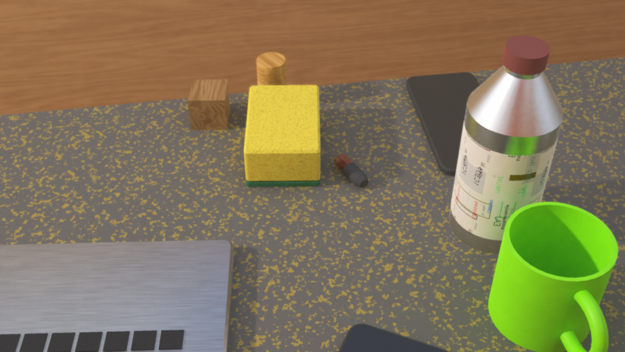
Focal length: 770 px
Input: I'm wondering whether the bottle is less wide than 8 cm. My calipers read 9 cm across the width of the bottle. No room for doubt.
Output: nope
